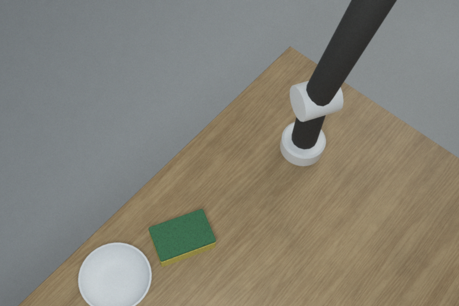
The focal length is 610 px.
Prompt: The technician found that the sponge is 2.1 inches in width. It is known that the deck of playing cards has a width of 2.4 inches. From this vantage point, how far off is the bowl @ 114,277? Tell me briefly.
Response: 30.7 inches.

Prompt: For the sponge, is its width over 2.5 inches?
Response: No.

